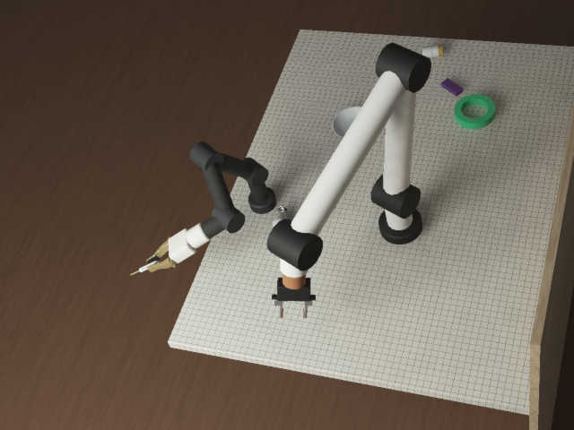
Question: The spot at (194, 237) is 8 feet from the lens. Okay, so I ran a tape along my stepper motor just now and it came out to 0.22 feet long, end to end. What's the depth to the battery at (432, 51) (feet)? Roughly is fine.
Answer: 10 feet

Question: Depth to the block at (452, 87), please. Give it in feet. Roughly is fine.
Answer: 9 feet

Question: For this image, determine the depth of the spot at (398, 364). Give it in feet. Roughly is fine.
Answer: 8 feet

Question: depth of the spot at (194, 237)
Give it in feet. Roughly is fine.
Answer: 8 feet

